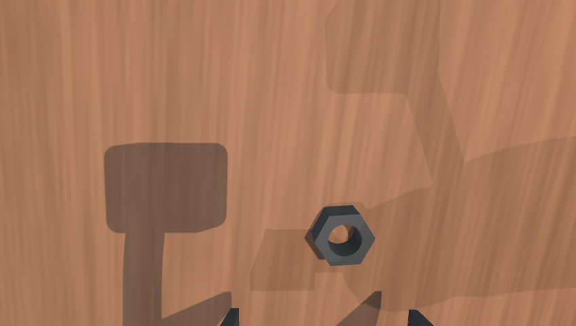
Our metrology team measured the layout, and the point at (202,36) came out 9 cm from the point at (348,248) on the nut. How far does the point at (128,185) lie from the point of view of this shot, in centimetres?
10
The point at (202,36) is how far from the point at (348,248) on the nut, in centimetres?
9
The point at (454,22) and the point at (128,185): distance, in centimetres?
13
